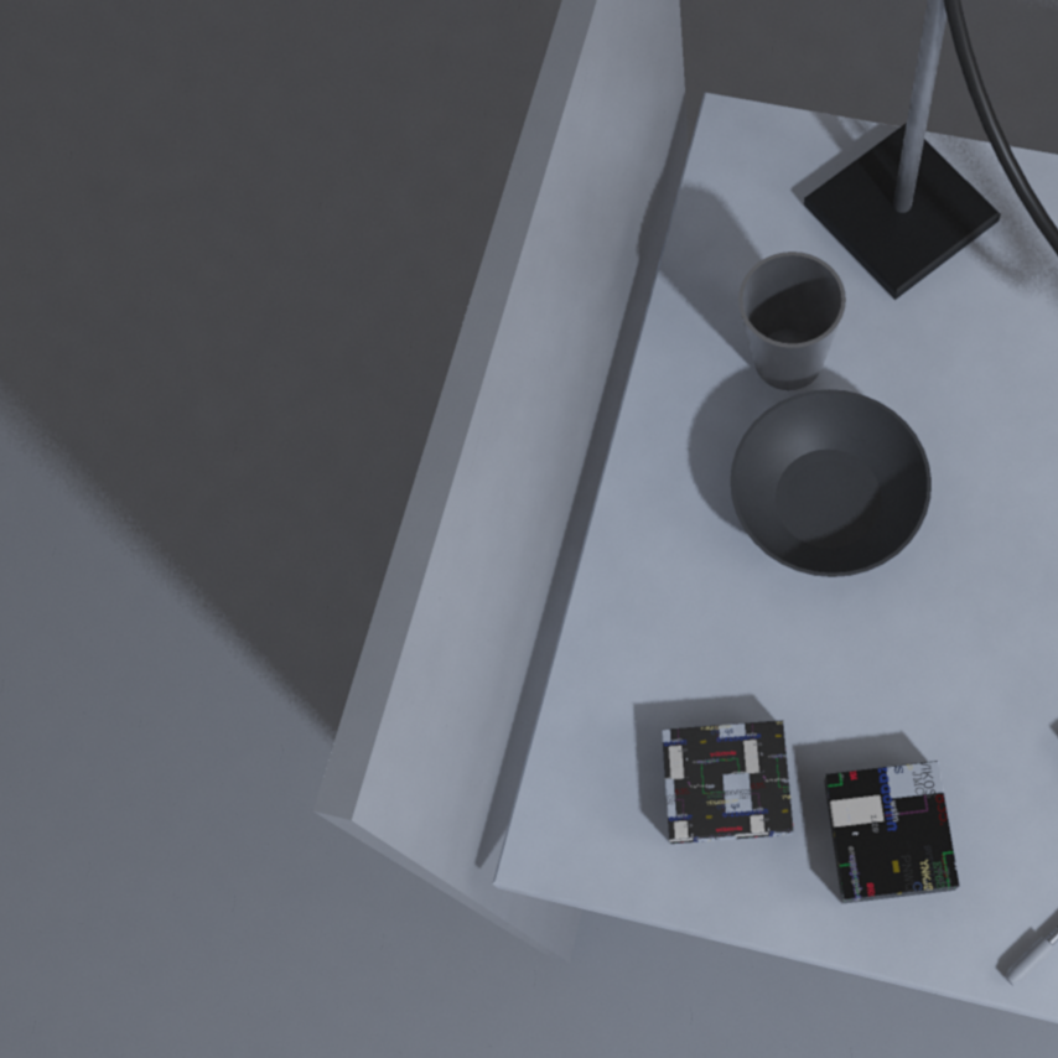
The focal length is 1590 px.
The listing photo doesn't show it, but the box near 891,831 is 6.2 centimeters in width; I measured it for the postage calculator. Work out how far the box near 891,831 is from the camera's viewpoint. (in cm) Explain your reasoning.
Real size ≈ 6.2 cm (your figure)
Edge pixels: (832, 840), (947, 823)
Apparent size = √((947 − 832)² + (840 − 823)²) = 116 px
Distance = focal length × real size ÷ apparent size = 1590 × 6.2 ÷ 116 = 85.0 cm
